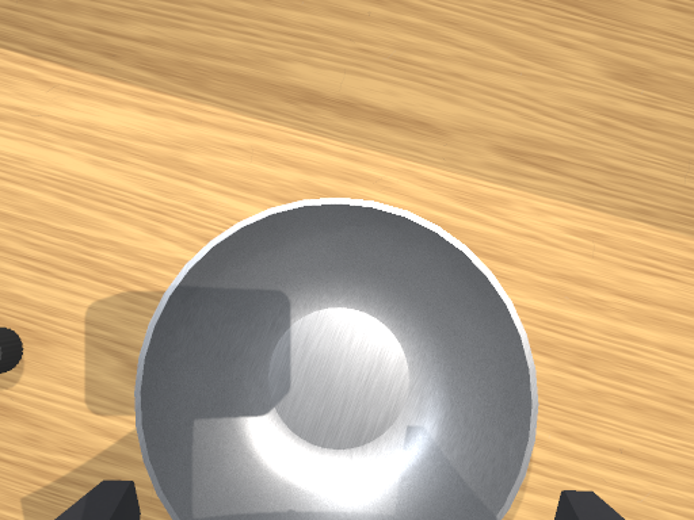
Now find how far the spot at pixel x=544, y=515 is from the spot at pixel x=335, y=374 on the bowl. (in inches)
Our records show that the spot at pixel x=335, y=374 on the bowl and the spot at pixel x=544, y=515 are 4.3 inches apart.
4.3 inches
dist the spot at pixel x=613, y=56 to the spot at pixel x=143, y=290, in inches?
9.4 inches
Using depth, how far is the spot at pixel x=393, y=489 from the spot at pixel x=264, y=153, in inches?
6.2 inches
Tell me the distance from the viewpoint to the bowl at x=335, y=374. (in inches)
8.1 inches
